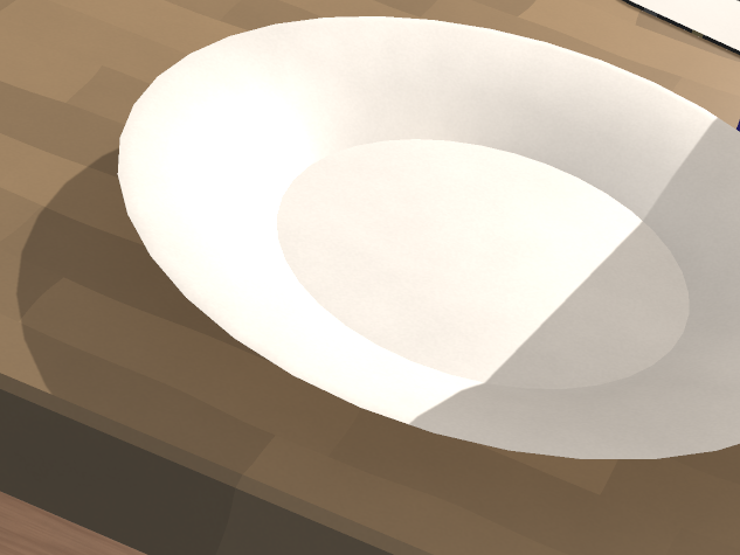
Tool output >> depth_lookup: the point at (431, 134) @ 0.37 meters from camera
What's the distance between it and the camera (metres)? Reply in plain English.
The camera is 0.37 meters from the point at (431, 134).

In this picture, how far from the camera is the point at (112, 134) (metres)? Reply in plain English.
The camera is 0.355 meters from the point at (112, 134).

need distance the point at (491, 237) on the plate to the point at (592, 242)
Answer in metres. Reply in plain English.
Straight line: 0.018 meters.

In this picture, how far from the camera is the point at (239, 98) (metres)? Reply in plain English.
0.355 meters from the camera.

